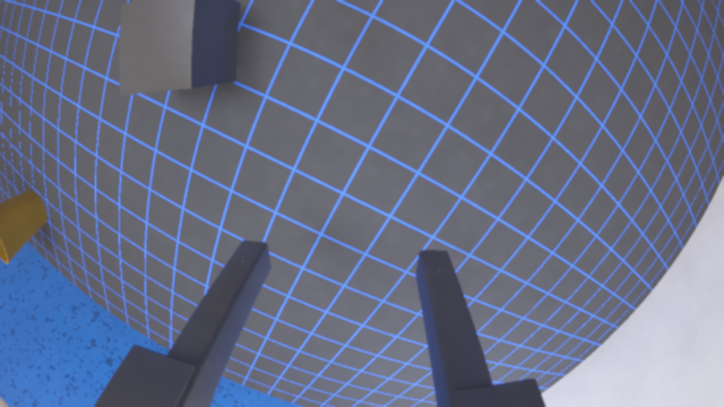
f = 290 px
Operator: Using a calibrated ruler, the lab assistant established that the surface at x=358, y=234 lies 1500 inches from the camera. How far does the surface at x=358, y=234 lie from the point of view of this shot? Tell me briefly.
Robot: 1500 inches can't be right. It looks like about 7.4 inches.
